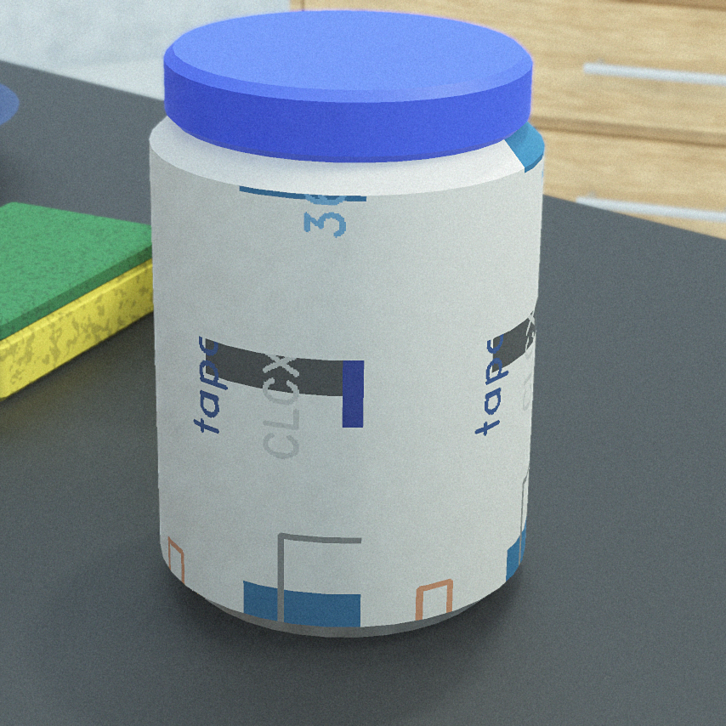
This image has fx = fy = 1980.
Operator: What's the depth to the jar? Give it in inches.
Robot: 15.8
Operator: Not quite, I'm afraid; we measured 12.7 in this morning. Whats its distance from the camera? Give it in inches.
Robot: 12.7
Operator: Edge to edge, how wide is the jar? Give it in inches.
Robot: 2.6
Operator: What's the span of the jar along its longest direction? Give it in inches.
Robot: 4.5
